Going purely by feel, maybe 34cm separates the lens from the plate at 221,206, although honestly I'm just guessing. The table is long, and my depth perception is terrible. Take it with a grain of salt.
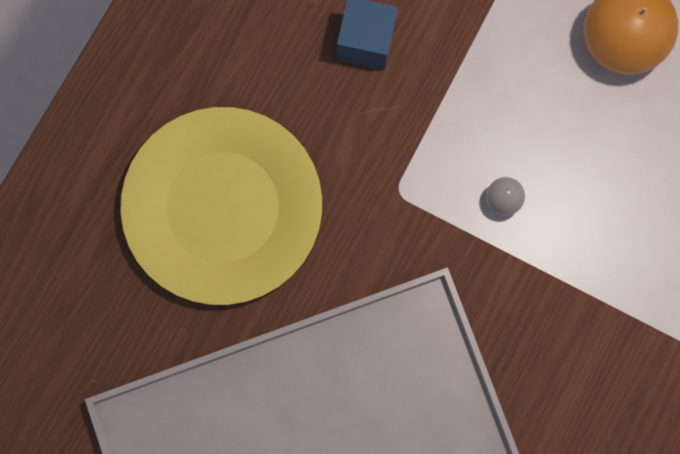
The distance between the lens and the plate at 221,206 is 96.7cm.
